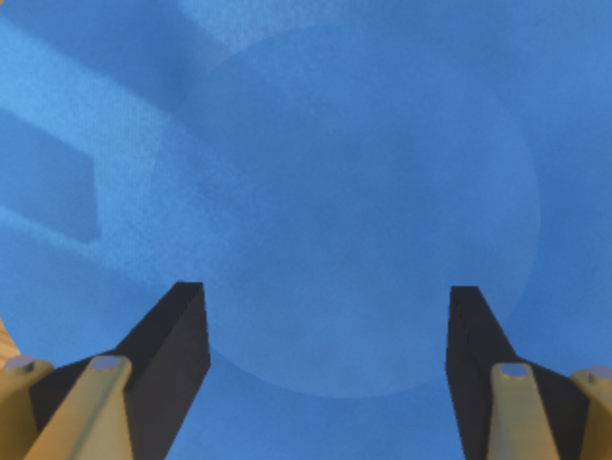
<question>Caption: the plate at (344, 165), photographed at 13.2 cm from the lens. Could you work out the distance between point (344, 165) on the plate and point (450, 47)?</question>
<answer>approximately 3.4 cm</answer>
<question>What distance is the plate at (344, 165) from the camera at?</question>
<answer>13.2 cm</answer>
